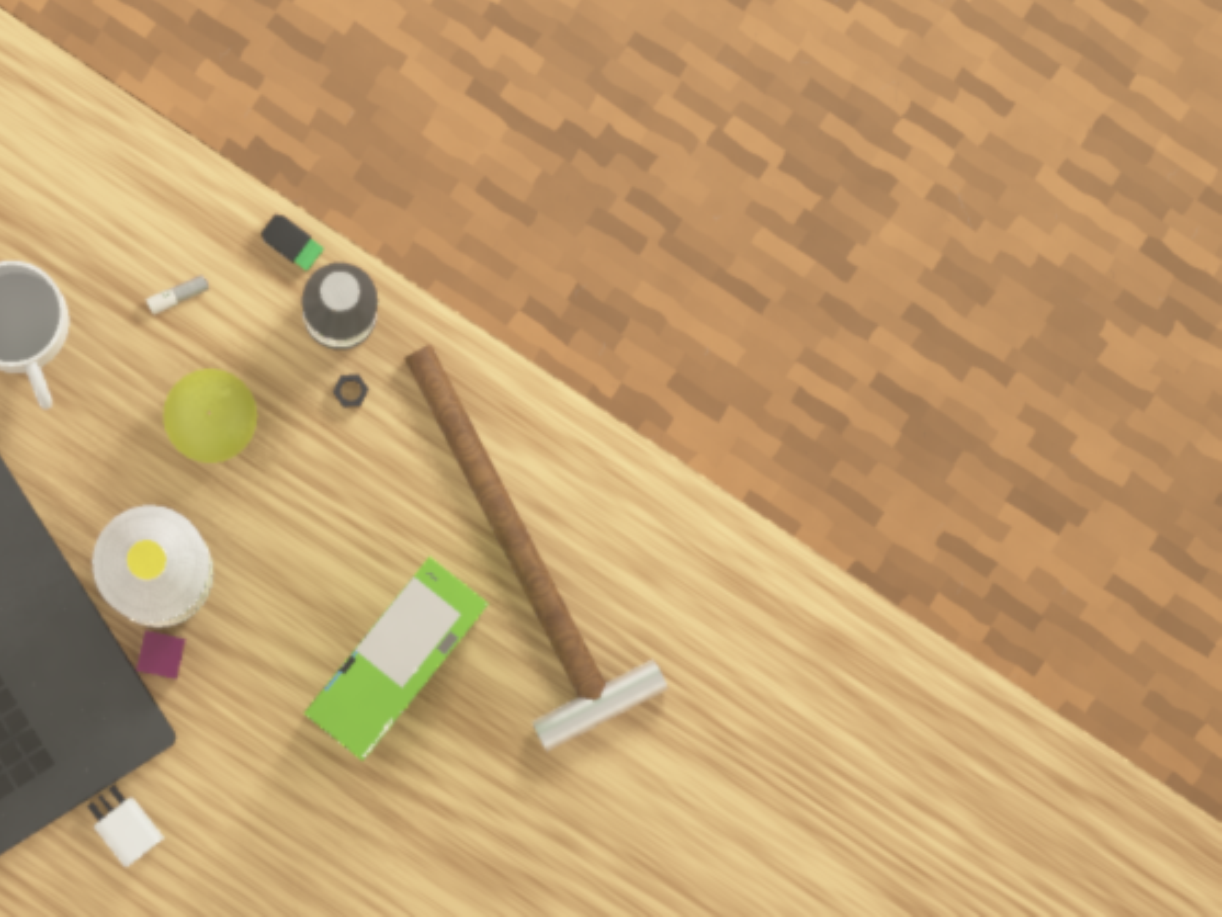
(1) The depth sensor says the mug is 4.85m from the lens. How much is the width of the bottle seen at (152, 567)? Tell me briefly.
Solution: 0.1m wide.
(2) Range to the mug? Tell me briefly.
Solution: 4.85m.
